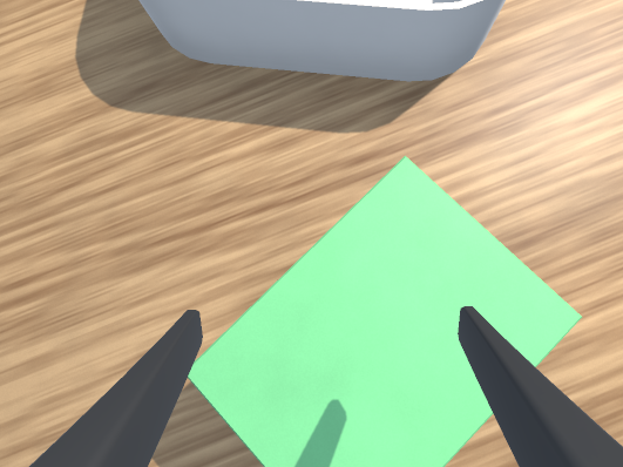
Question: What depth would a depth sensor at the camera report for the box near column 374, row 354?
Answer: 6.7 inches

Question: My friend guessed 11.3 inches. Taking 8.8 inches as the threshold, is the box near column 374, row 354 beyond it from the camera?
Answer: nope

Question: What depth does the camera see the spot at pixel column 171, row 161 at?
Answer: 10.6 inches

